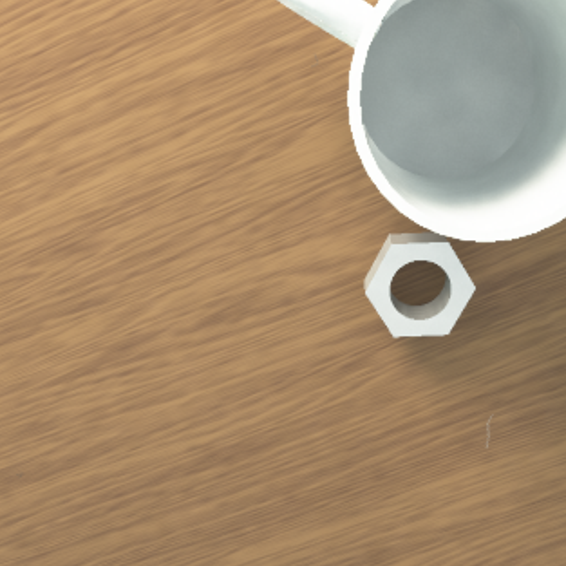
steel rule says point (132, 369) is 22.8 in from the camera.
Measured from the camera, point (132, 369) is 22.8 in away.
